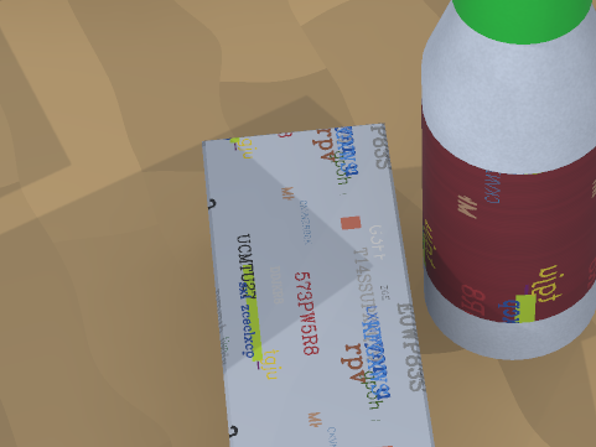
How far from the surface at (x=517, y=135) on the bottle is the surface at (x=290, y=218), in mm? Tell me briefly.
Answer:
Straight line: 69 millimeters.
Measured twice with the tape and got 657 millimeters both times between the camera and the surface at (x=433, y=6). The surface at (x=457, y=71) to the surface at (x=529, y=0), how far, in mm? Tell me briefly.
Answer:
I get 29 millimeters.
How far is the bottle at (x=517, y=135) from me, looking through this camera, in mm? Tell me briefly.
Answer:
The camera is 519 millimeters from the bottle at (x=517, y=135).
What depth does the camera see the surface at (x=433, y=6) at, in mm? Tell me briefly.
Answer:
657 millimeters.
